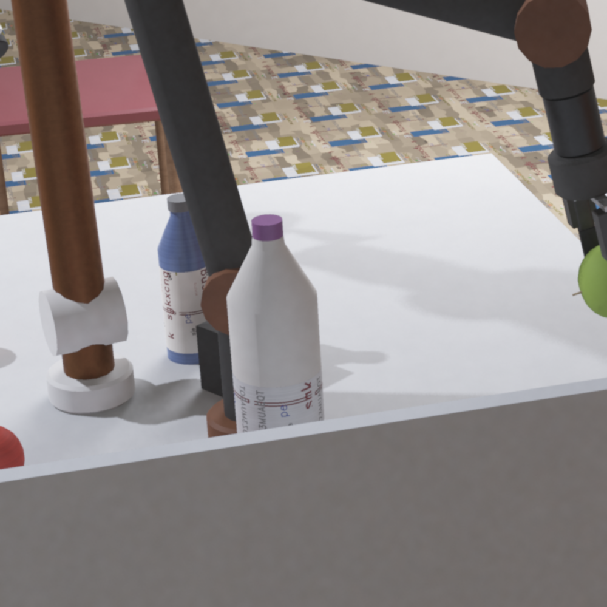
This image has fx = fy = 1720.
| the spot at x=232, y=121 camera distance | 4.9 m |
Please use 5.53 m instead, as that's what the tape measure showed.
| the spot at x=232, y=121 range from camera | 5.53 m |
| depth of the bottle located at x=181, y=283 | 2.29 m |
